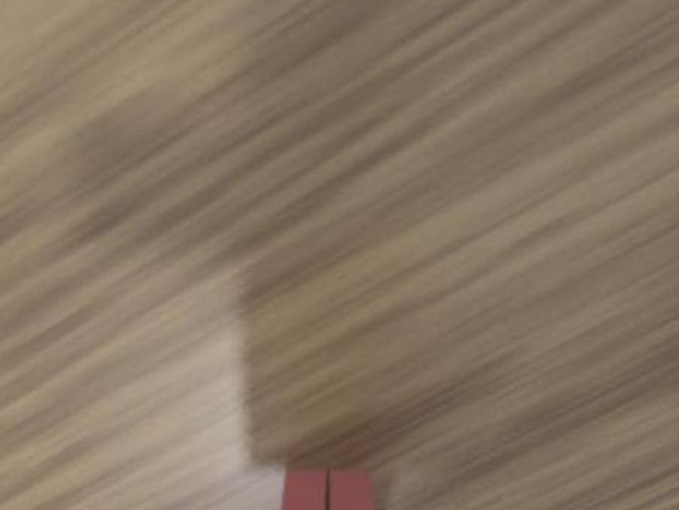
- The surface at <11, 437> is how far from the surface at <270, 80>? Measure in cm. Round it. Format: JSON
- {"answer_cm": 7}
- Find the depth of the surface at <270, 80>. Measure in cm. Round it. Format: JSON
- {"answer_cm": 8}
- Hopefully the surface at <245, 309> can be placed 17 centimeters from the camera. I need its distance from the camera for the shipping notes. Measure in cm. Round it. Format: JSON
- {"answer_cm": 9}
